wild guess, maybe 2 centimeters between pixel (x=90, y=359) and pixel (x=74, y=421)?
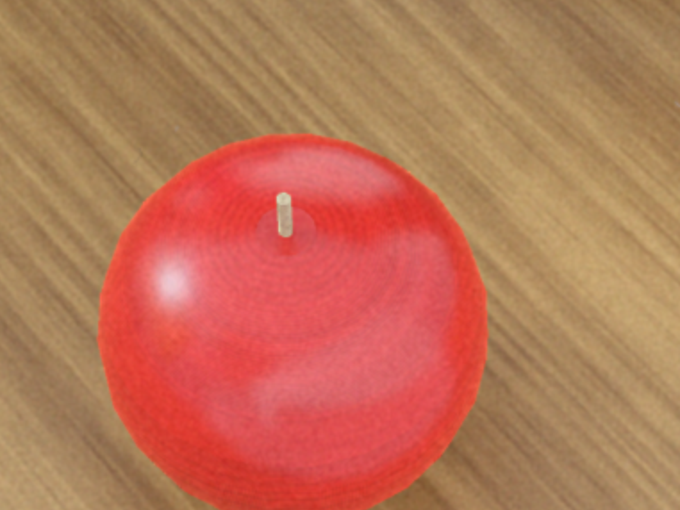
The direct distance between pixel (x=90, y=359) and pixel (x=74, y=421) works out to 1.4 centimeters.
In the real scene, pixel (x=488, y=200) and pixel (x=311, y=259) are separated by 9.3 centimeters, point to point.
